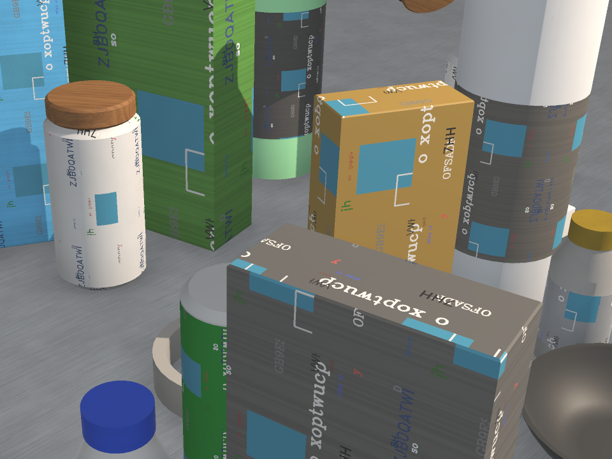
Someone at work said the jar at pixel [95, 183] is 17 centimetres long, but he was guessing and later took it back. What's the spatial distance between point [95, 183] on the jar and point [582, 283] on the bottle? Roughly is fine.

approx. 32 centimetres

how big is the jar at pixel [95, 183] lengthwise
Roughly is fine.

approx. 15 centimetres

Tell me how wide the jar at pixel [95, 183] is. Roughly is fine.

approx. 7 centimetres

